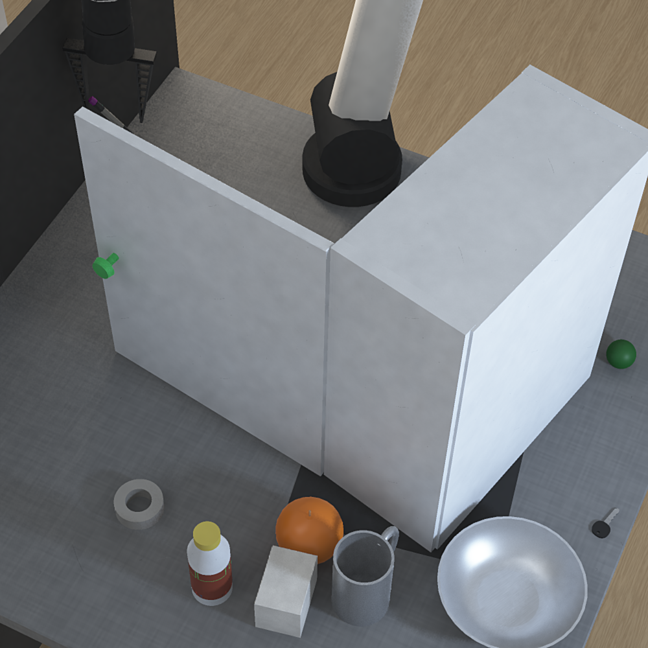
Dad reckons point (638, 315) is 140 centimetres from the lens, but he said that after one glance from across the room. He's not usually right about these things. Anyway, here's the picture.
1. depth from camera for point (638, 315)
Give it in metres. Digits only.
1.92
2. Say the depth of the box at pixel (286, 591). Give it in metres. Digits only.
1.61
